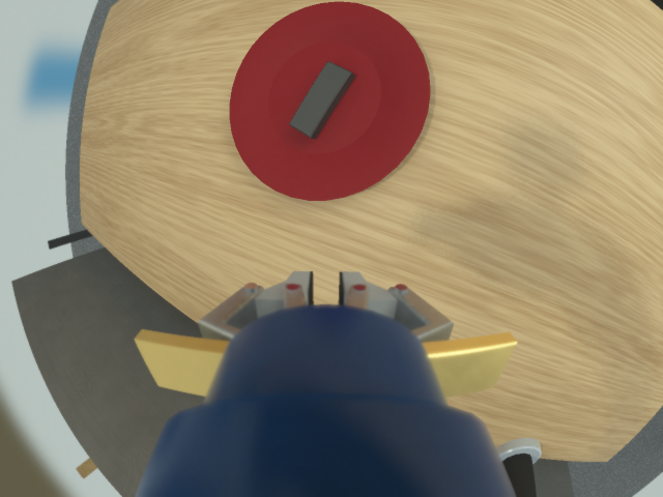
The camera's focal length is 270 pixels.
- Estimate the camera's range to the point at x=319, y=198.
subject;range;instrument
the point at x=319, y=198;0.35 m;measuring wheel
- 0.35 m
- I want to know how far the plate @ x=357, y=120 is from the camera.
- ~0.321 m
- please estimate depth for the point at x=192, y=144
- ~0.441 m
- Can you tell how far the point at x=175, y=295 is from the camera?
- ~0.584 m
